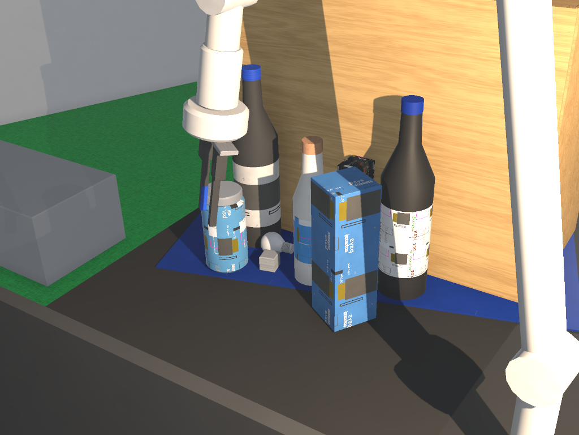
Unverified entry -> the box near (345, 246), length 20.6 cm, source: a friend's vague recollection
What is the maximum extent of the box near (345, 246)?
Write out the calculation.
Distance ~ 97.2 cm
Edge pixels: (346, 168), (346, 327)
Span in pixels = 327 - 168 = 159 px
Focal length ~ 710 px
True span = distance * span in pixels / focal length = 97.2 * 159 / 710 = 21.8 cm
